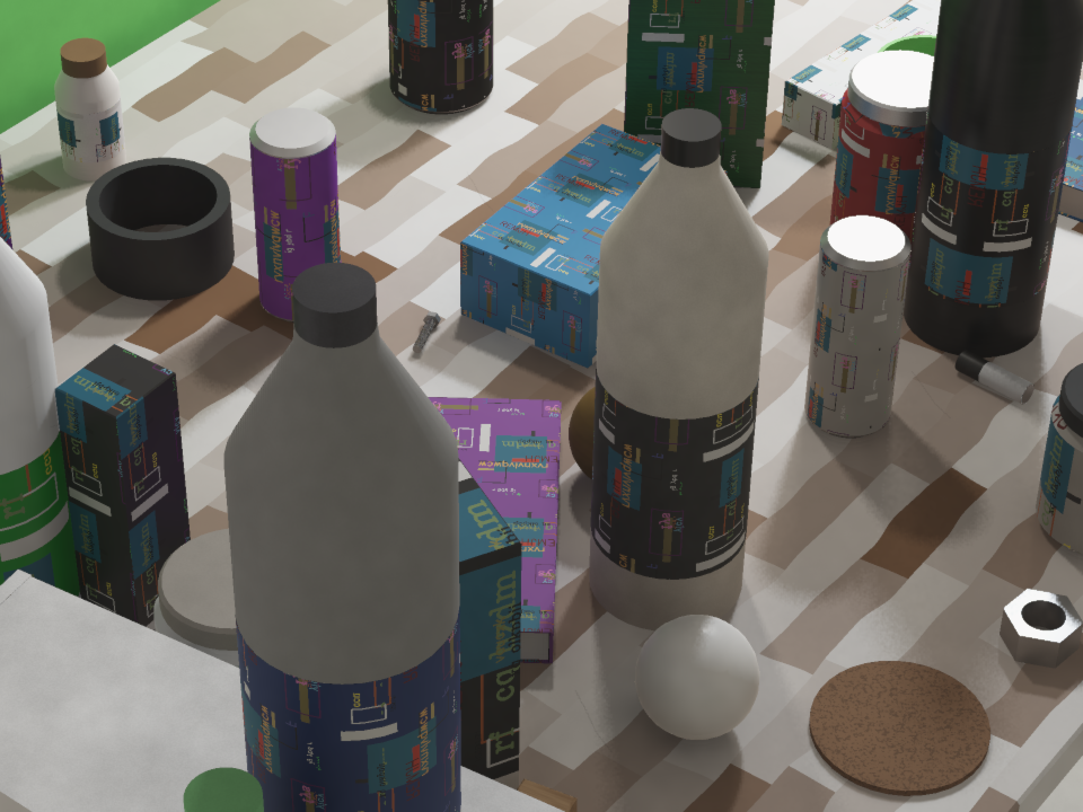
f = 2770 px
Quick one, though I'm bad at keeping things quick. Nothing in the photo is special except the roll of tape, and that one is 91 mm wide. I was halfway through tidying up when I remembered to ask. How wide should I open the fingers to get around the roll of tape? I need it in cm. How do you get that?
Real size = 9.1 cm (from the question)
No estimate is needed, so the answer is 9.1 cm.
